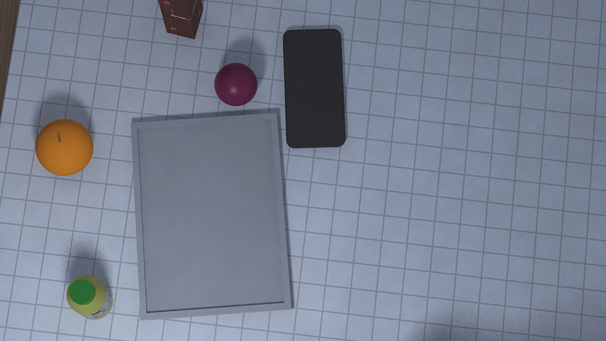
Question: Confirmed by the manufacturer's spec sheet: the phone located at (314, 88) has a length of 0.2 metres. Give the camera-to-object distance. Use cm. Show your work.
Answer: True size ~ 20.0 cm, as given
Edge pixels: (312, 29), (316, 147)
Apparent size = sqrt((316 - 312)**2 + (147 - 29)**2) = 118 px
Focal length ~ 1270 px
Depth = focal length * true size / apparent size = 1270 * 20.0 / 118 = 215.3 cm
